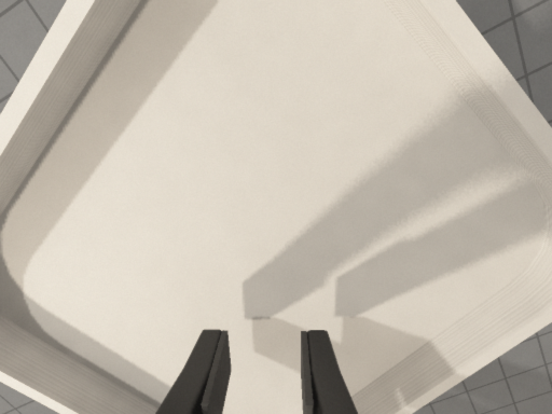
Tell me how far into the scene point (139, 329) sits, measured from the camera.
Approx. 5.7 inches.
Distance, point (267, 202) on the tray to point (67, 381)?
Approx. 5.2 inches.
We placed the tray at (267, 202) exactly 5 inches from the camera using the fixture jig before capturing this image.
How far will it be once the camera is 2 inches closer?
3 inches.
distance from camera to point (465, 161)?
Approx. 4.8 inches.
